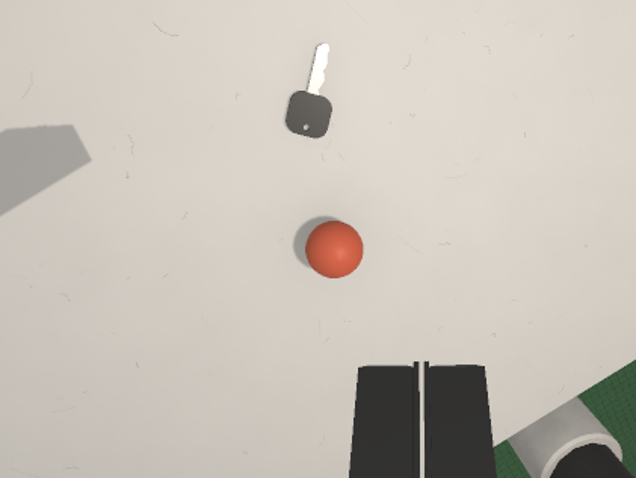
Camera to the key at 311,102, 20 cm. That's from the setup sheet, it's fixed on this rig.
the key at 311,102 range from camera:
20 cm
